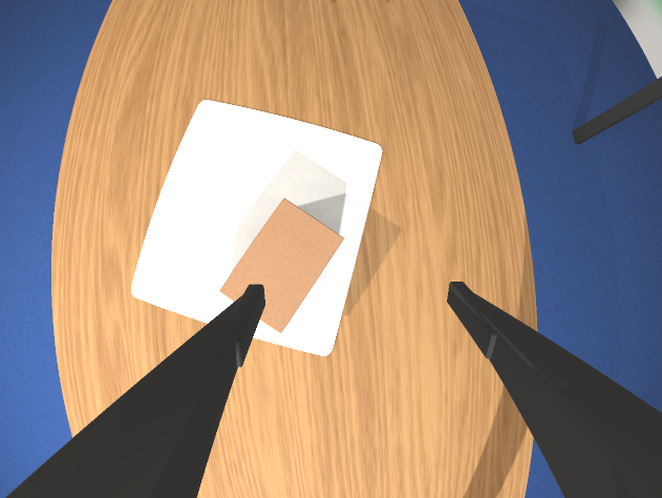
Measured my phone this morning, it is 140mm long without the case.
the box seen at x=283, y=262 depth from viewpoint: 321mm.
